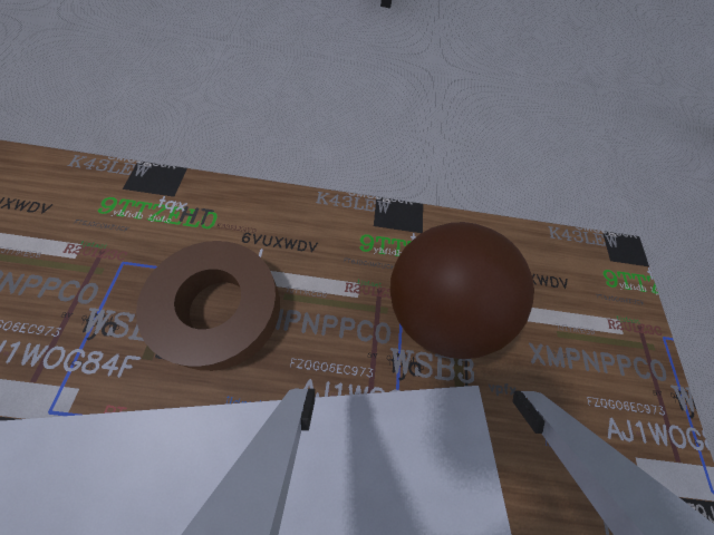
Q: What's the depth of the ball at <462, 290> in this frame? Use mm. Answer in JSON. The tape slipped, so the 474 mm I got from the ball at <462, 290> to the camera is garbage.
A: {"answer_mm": 121}
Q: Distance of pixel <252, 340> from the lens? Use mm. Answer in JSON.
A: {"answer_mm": 148}
